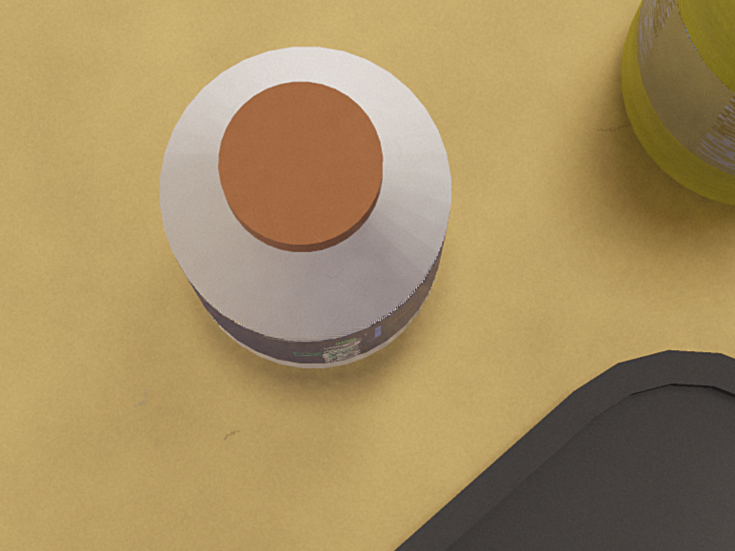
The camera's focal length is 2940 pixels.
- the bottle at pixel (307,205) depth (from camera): 53.2 centimetres
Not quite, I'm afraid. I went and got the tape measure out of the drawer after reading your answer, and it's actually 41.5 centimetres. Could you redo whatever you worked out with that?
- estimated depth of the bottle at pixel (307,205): 41.5 centimetres
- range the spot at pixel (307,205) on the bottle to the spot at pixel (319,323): 3.1 centimetres
